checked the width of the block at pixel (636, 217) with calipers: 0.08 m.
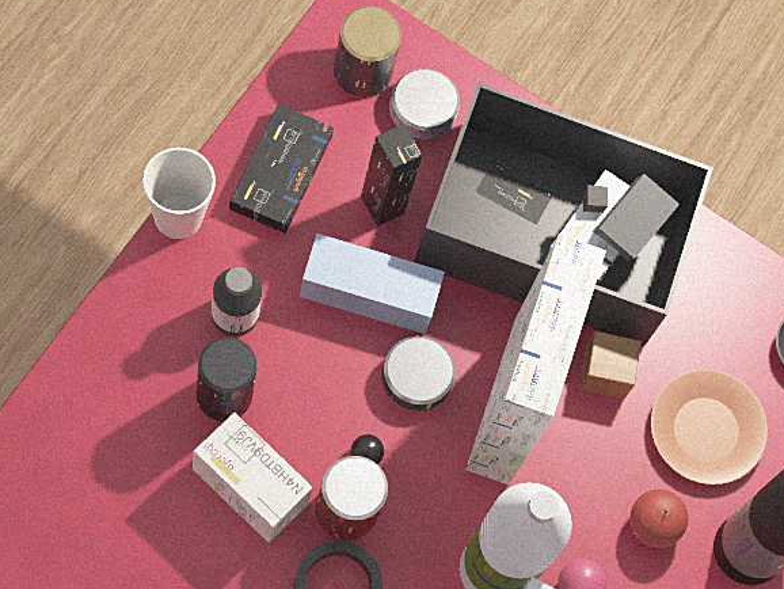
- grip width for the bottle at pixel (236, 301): 0.08 m
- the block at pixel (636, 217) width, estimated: 0.08 m
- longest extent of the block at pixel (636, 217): 0.12 m
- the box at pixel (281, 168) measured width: 0.1 m
